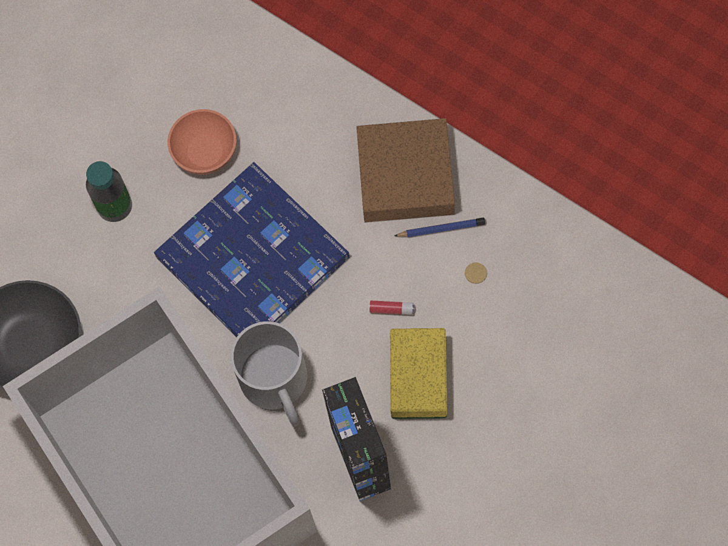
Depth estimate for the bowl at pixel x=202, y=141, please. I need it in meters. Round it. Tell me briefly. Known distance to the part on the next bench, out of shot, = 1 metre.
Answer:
I'd estimate 2.2 metres.
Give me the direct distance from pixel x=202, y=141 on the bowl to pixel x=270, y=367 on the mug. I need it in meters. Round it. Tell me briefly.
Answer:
That's roughly 0.3 metres.
